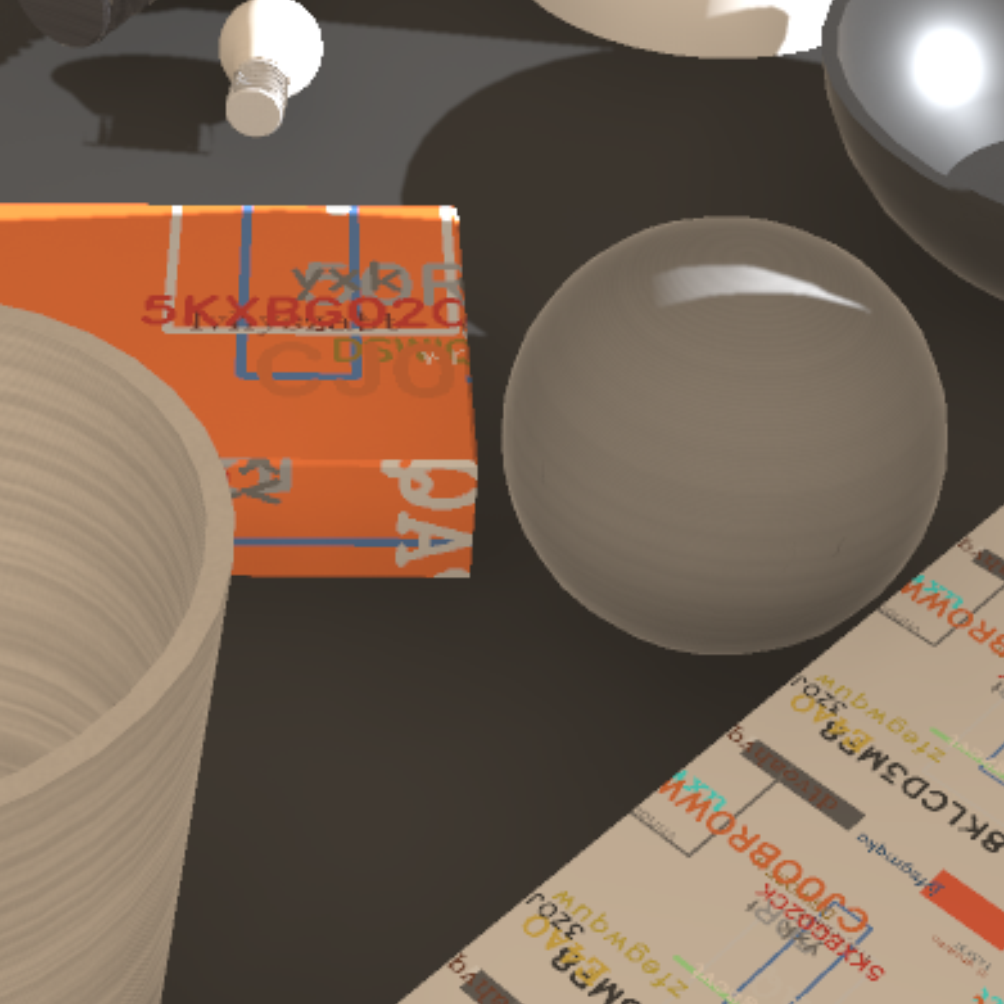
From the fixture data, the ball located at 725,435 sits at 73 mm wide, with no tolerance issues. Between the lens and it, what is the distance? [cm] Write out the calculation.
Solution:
Actual size ~ 7.3 cm (your figure)
Edges: (502, 435), (946, 435)
Size in pixels = 946 - 502 = 444 px
Focal length ~ 2230 px
Depth = focal length * actual size / size in pixels = 2230 * 7.3 / 444 = 36.7 cm
